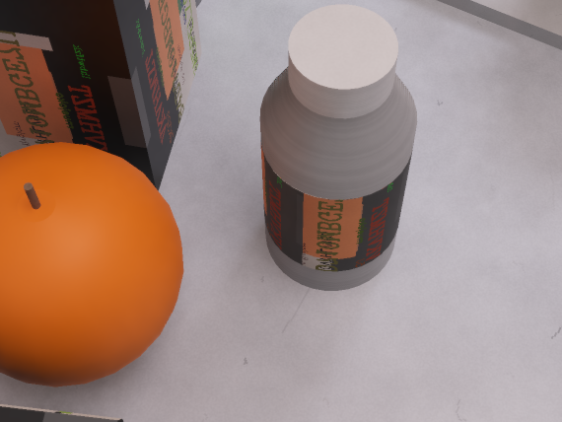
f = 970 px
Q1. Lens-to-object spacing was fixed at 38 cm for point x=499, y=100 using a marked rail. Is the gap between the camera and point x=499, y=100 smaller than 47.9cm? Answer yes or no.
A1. Yes.

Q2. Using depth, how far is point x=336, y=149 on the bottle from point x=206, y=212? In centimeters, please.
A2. 9.6cm.

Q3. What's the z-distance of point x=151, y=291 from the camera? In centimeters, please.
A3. 28.4cm.

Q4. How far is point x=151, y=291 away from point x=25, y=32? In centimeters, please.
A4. 8.7cm.

